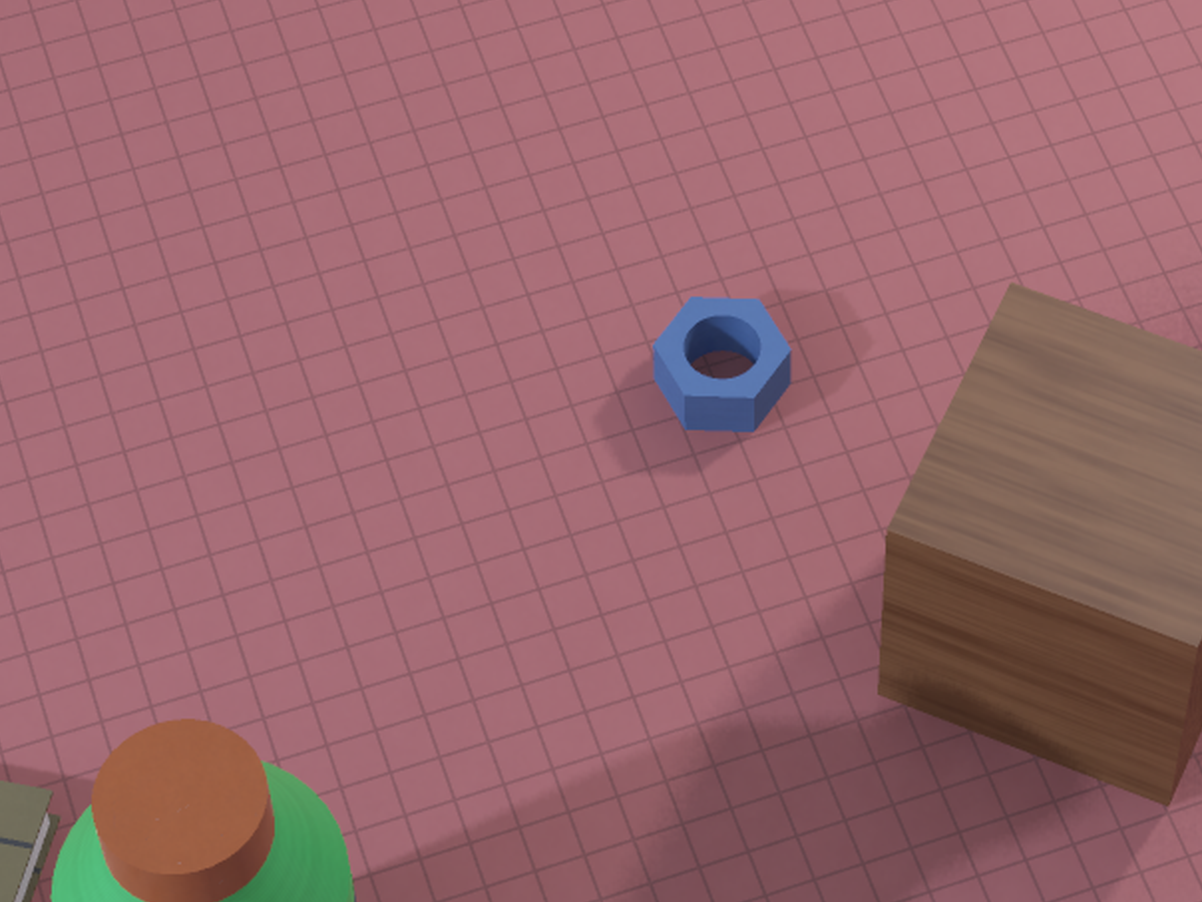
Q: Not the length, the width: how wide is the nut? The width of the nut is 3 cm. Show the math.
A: Physical size = 3.0 cm (from the question)
So the width is 3.0 cm.
